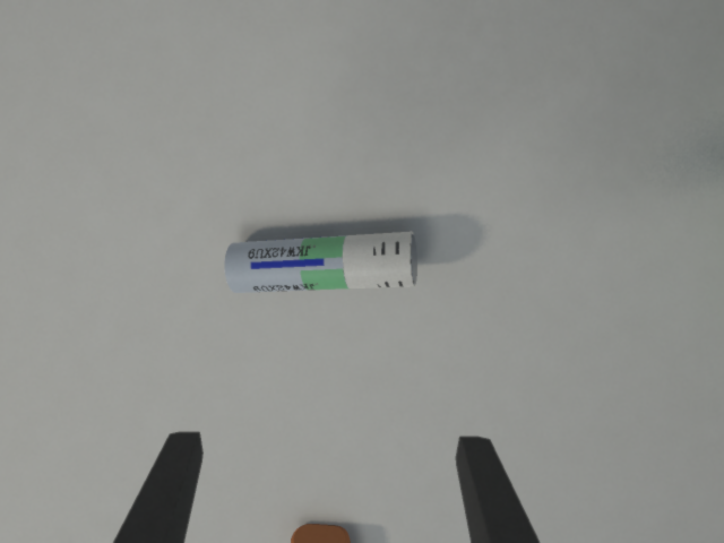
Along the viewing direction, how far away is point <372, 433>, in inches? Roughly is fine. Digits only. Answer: 10
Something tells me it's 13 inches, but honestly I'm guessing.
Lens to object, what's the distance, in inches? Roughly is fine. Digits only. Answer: 10
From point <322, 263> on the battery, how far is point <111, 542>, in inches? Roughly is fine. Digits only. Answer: 10
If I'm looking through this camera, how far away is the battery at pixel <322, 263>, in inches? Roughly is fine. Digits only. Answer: 7
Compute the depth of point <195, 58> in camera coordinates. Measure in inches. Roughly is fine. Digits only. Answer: 7
